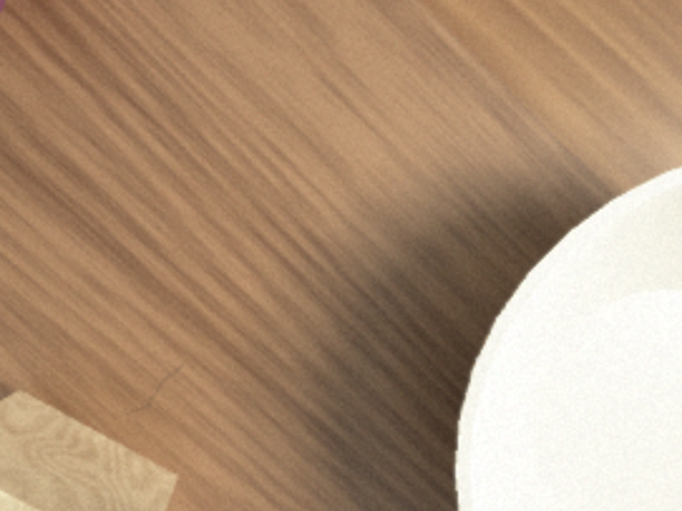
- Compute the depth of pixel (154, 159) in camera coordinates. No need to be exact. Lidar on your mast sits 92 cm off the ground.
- 15 cm
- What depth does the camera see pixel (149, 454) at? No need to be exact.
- 15 cm
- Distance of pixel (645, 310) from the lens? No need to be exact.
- 16 cm
